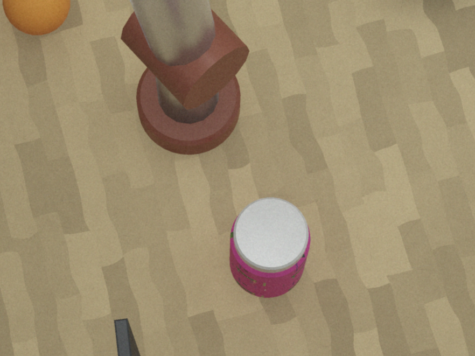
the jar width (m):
0.07
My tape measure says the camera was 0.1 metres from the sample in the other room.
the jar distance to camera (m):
1.16
